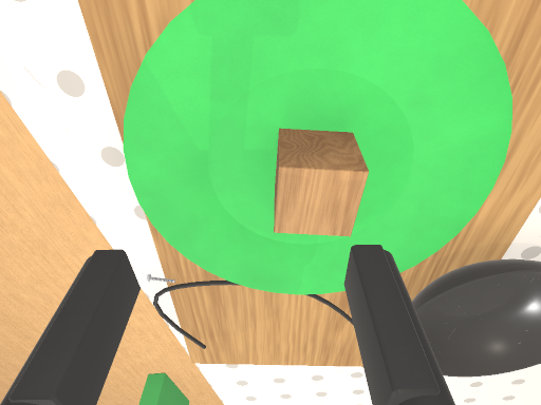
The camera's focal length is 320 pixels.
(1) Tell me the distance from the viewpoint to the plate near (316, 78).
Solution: Approximately 19.2 centimetres
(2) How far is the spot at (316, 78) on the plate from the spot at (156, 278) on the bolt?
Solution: Approximately 23.3 centimetres
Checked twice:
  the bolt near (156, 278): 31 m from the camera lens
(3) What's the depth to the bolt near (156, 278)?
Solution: Roughly 31 centimetres. The 31 m figure must have the wrong number or unit.
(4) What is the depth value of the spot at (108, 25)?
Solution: Approximately 18 centimetres
